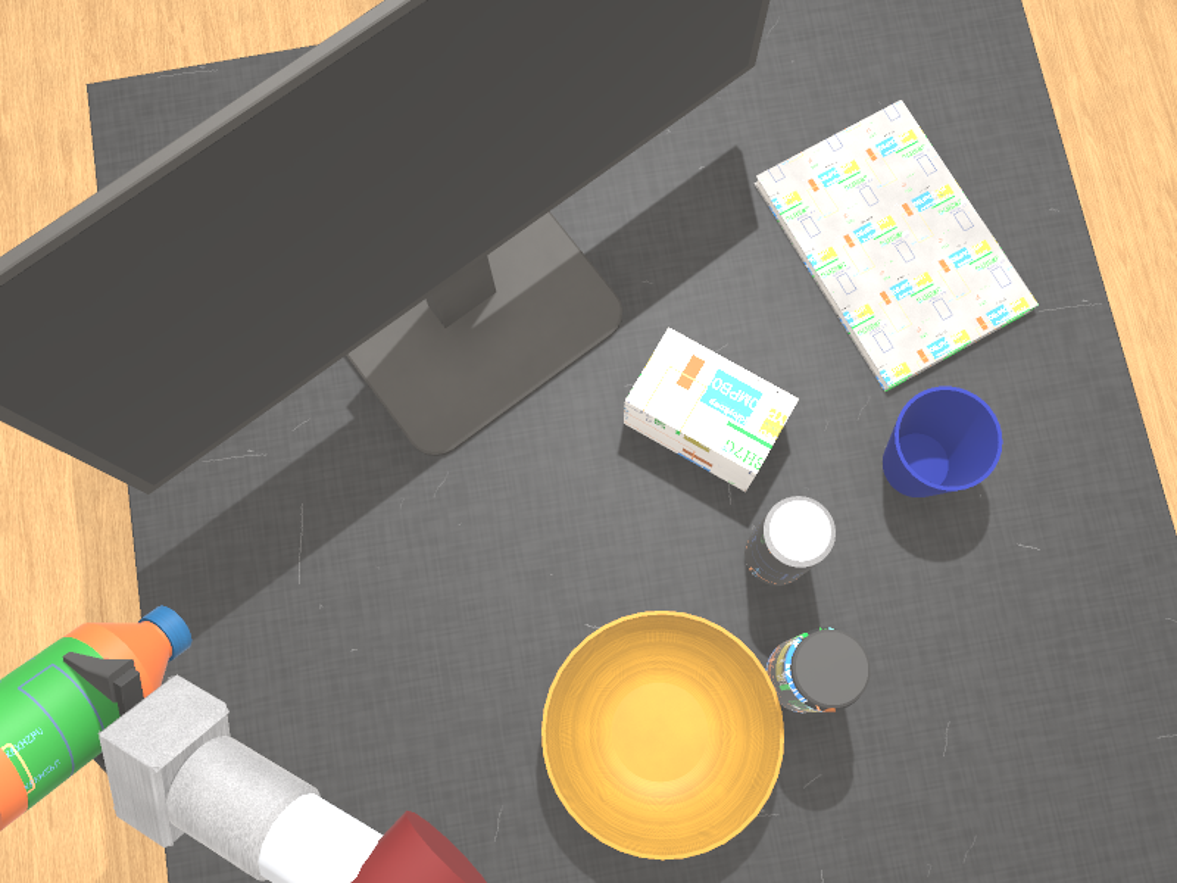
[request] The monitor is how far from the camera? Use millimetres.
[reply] 792 mm.
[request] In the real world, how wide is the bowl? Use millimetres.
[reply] 187 mm.
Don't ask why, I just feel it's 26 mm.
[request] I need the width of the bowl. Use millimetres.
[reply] 187 mm.
